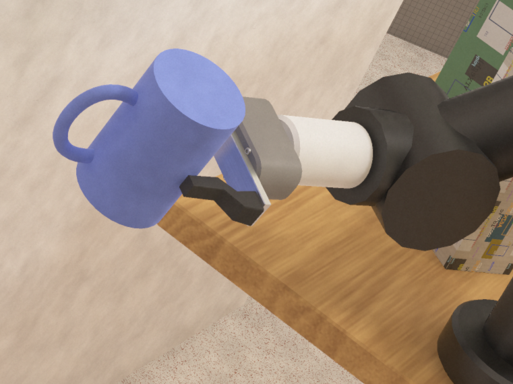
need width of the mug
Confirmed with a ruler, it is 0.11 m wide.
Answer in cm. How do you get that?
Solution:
Real size = 11.0 cm (from the question)
Answer: 11.0 cm
